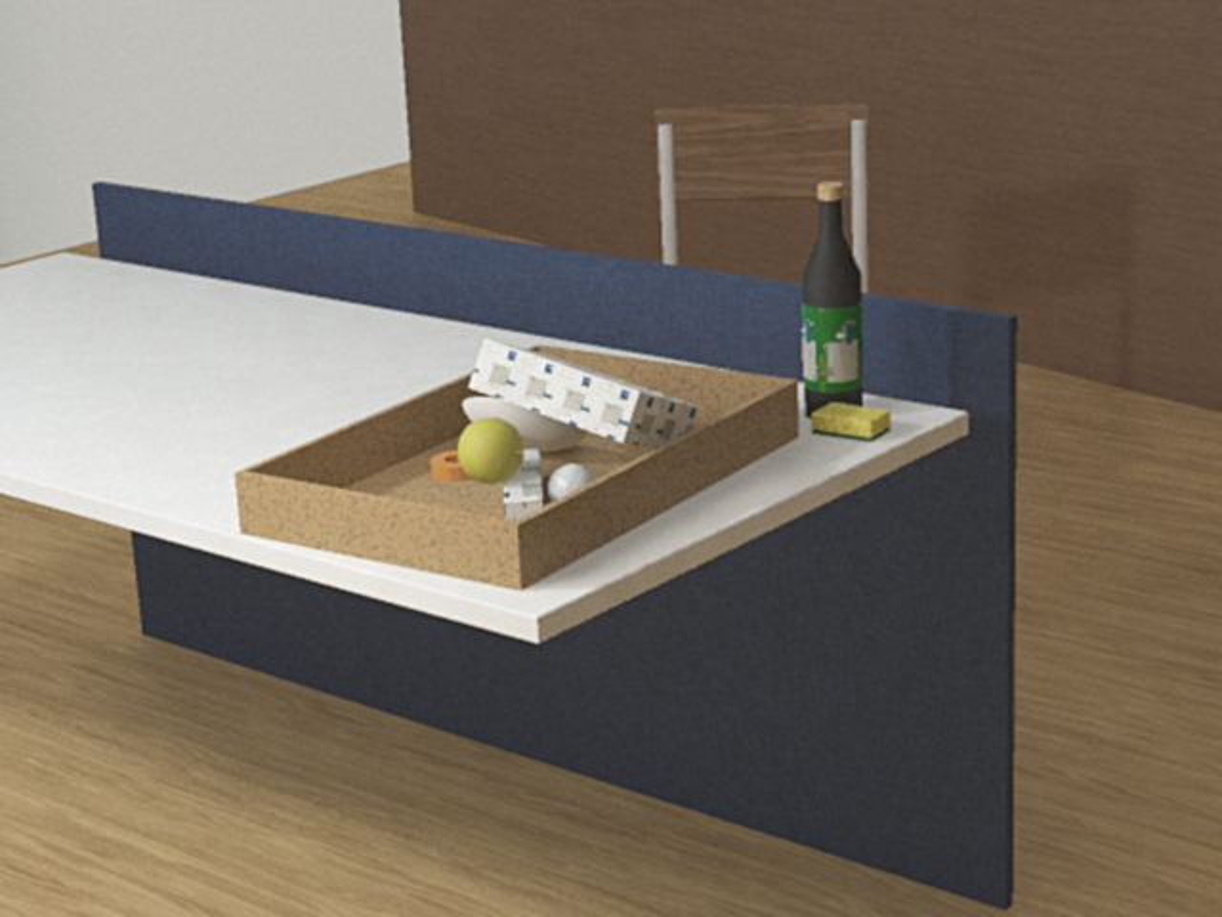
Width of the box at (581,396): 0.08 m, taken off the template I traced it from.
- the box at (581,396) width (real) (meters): 0.08
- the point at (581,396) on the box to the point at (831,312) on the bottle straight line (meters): 0.54
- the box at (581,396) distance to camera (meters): 3.52
